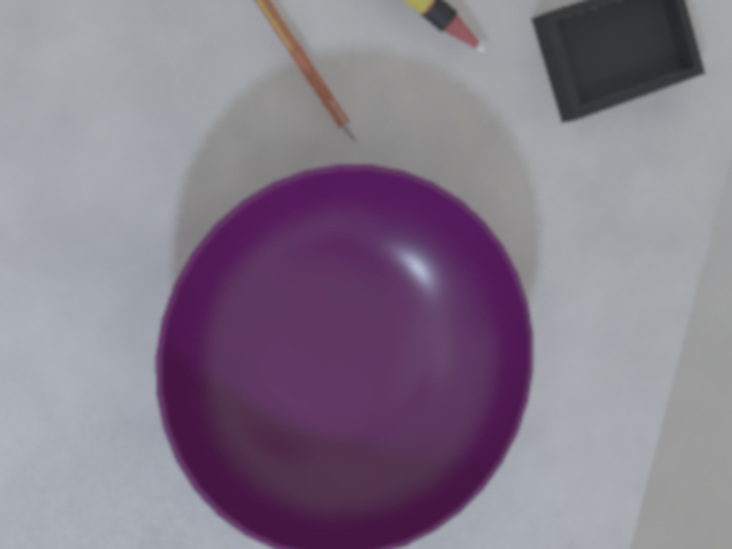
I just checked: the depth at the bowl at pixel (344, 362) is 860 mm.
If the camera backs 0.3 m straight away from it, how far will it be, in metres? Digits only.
1.16
